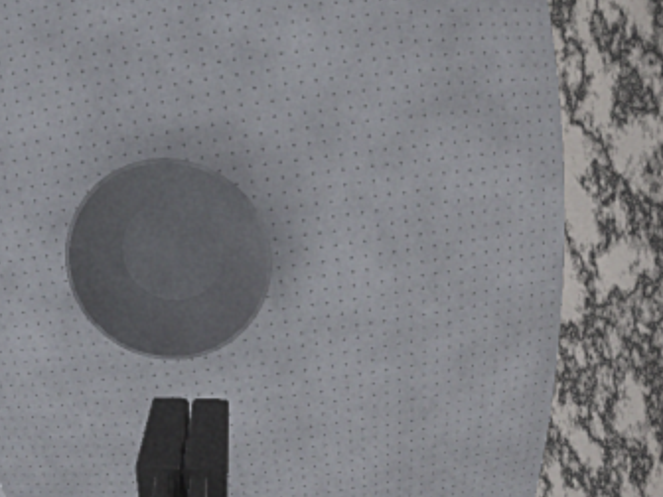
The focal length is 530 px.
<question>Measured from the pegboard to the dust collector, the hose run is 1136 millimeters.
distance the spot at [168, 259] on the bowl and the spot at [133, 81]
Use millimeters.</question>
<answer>They're about 125 millimeters apart.</answer>
